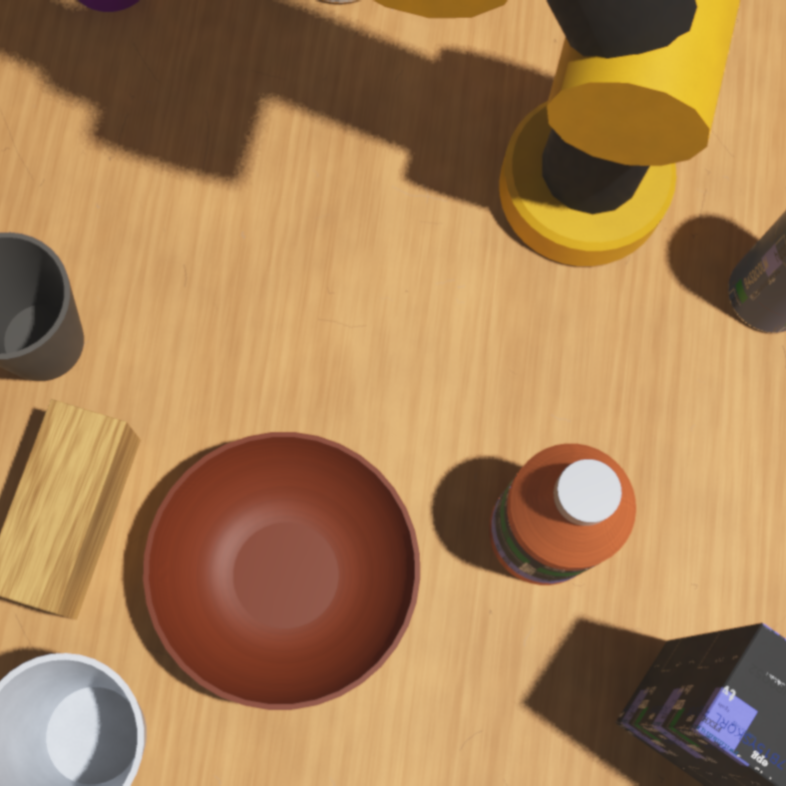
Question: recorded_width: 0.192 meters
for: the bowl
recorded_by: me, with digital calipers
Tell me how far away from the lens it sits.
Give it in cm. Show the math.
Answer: Actual span ≈ 19.2 cm (as stated)
Edges: (144, 571), (419, 571)
Span in pixels = 419 - 144 = 275 px
Focal length ≈ 1220 px
Distance = focal length * actual span / span in pixels = 1220 * 19.2 / 275 = 85.2 cm
